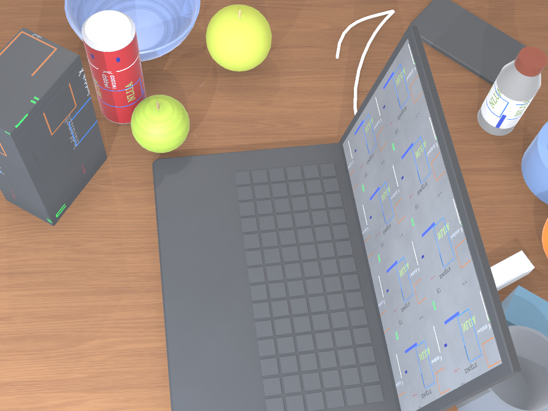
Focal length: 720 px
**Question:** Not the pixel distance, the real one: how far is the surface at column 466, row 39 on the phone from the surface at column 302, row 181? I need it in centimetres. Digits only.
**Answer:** 30.1

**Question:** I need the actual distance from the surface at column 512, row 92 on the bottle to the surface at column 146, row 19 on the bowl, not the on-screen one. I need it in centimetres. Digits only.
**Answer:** 44.2

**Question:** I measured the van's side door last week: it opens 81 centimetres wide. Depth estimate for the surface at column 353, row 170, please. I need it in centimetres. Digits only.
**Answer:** 77.4

